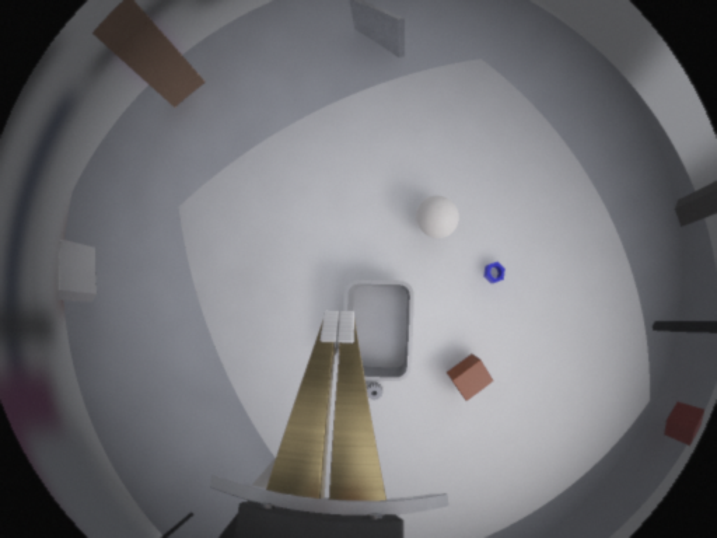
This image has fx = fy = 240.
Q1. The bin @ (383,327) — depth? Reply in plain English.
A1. The camera sees the bin @ (383,327) at a depth of 365 mm.

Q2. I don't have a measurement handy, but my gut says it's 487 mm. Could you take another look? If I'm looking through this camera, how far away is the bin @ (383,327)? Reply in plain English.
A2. Relative to the camera, the bin @ (383,327) sits at a depth of 365 mm.

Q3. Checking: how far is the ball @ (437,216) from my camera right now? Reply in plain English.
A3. Along the camera's viewing axis, the ball @ (437,216) is 314 mm out.

